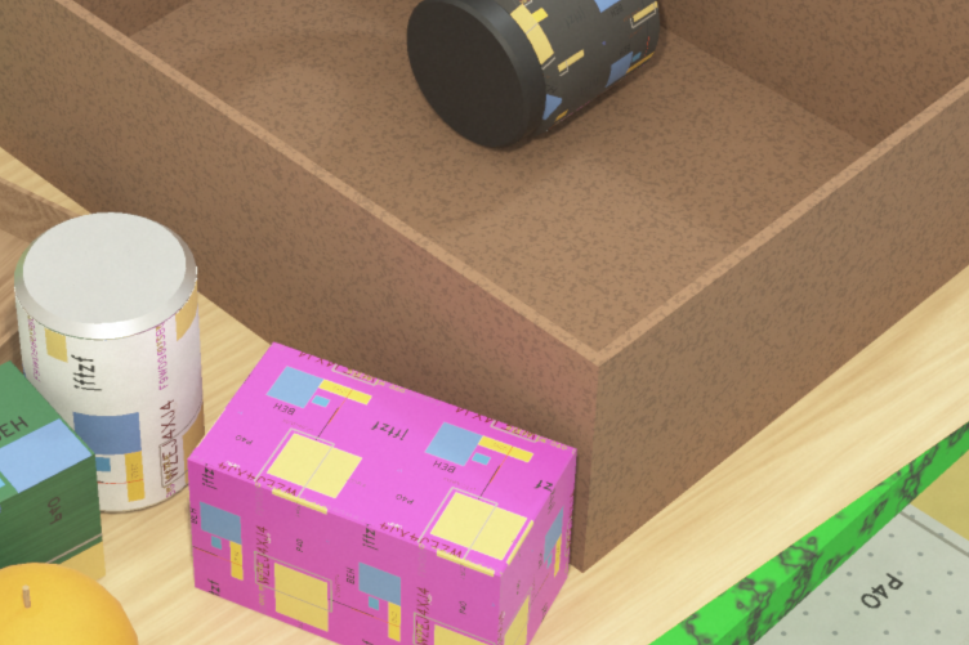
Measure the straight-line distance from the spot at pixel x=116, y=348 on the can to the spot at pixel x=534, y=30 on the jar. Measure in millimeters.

291 millimetres

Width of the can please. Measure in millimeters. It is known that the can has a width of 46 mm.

46 millimetres

